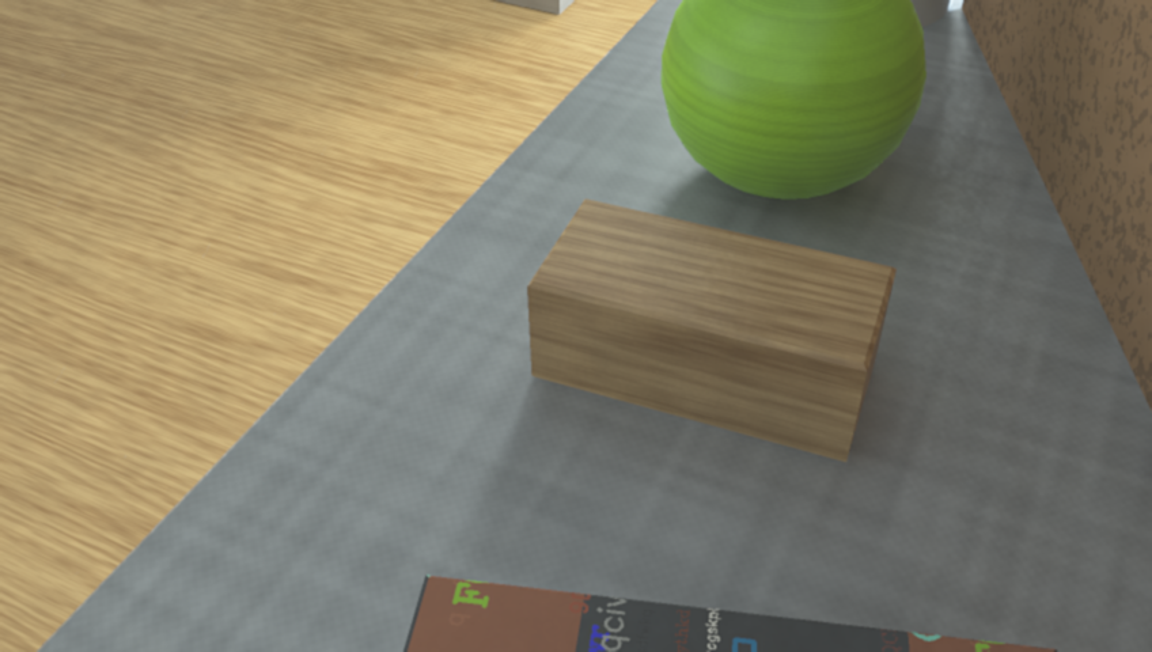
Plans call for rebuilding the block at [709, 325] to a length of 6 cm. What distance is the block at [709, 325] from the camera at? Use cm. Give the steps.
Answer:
Real size: about 6.5 cm
Endpoints: (535, 273), (872, 365)
Apparent size = sqrt((872 - 535)^2 + (365 - 273)^2) = 349 px
Focal length: about 1110 px
Depth = focal length * real size / apparent size = 1110 * 6.5 / 349 = 20.7 cm
